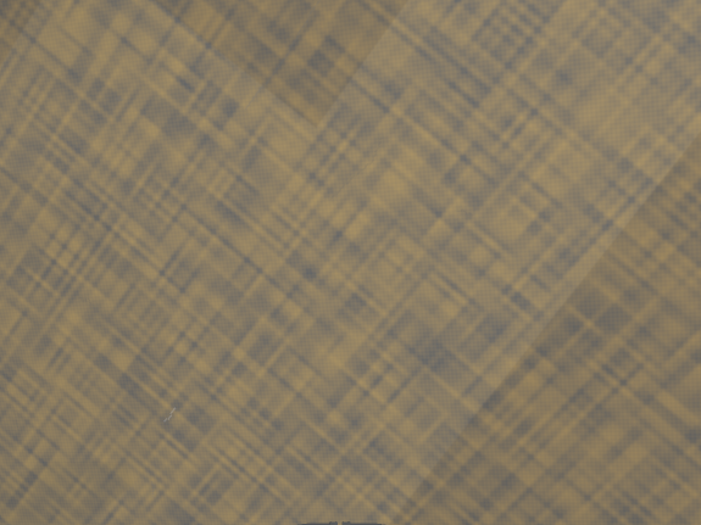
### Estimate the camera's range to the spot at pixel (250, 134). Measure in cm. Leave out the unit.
20.8

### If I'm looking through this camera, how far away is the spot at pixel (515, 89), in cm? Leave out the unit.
19.3

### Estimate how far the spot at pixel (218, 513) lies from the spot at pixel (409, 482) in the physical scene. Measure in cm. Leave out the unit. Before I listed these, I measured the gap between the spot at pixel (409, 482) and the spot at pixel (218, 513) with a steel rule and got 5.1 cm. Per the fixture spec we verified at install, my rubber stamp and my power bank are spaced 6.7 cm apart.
5.1

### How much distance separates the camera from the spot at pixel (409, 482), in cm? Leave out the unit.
22.1

